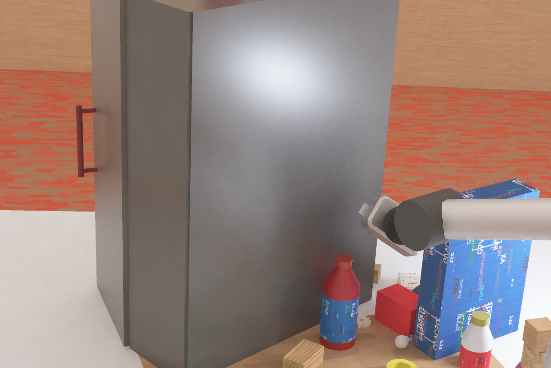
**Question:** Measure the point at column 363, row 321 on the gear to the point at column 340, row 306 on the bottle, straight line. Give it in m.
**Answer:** 0.14 m

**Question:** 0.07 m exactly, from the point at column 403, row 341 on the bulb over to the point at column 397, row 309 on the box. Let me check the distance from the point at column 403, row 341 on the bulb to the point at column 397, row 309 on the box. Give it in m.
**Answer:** 0.07 m

